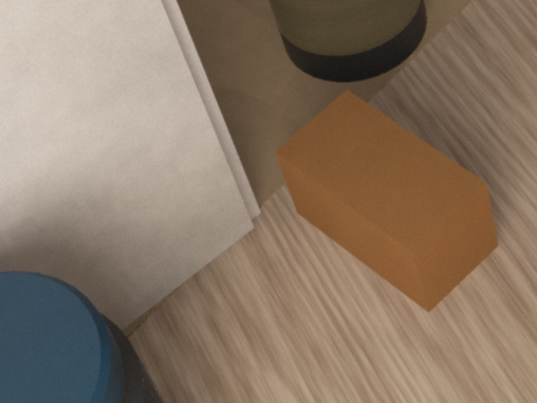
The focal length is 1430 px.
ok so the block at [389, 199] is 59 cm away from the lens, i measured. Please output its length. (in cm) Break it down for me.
Depth = 59.0 cm (from the question)
Edge pixels: (301, 129), (479, 264)
Size in the image = √((479 - 301)² + (264 - 129)²) = 223 px
Actual size = depth × size in the image / focal length = 59.0 × 223 / 1430 = 9.2 cm
